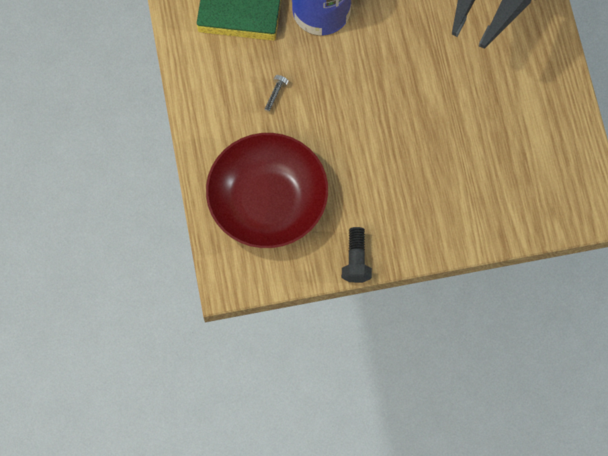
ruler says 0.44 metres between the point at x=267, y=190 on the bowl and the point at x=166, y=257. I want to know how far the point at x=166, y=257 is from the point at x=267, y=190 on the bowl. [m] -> 0.44 metres
